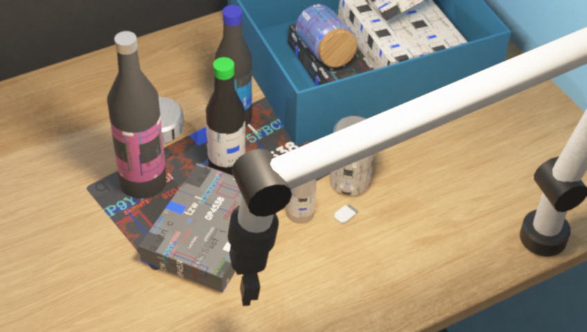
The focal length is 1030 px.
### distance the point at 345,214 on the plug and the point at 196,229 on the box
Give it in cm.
Approx. 24 cm

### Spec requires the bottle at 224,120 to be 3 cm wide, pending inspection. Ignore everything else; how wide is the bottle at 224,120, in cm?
Approx. 6 cm

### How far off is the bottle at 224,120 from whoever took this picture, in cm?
Approx. 156 cm

